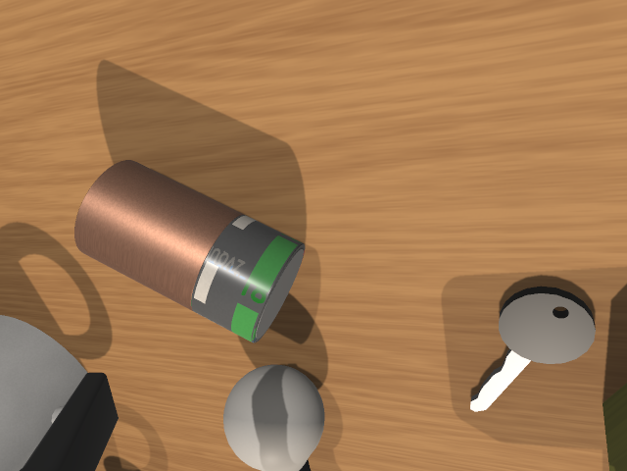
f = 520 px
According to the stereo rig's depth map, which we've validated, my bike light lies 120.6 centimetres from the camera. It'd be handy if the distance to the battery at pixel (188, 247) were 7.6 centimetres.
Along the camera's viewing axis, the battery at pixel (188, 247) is 14.4 centimetres out.
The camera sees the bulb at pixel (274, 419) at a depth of 16.8 centimetres.
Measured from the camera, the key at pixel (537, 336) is 14.7 centimetres away.
